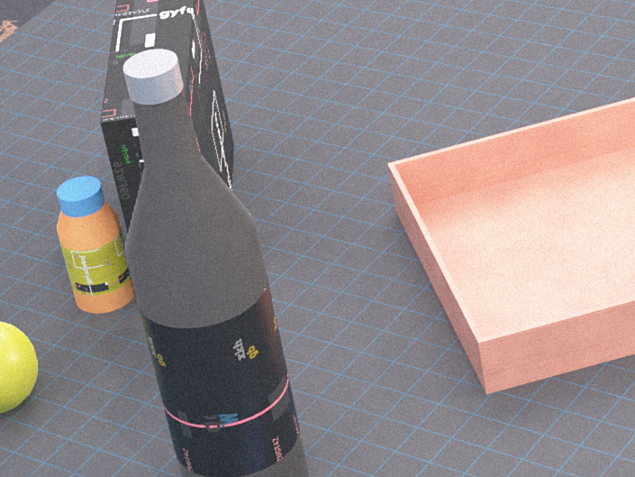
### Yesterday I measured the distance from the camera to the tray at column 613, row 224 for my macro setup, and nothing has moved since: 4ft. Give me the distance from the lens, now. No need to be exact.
The tray at column 613, row 224 has a depth from the camera of 4ft.

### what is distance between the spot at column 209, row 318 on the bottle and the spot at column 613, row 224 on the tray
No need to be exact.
Between the spot at column 209, row 318 on the bottle and the spot at column 613, row 224 on the tray, the distance is 1ft.

